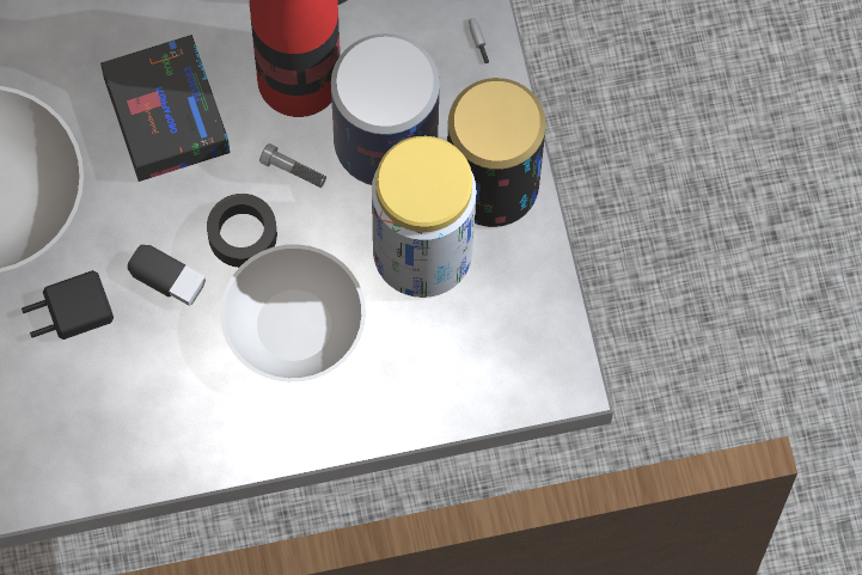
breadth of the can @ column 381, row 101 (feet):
0.2
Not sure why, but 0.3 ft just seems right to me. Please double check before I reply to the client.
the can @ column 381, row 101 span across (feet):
0.2
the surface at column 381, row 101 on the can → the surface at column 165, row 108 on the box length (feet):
0.6
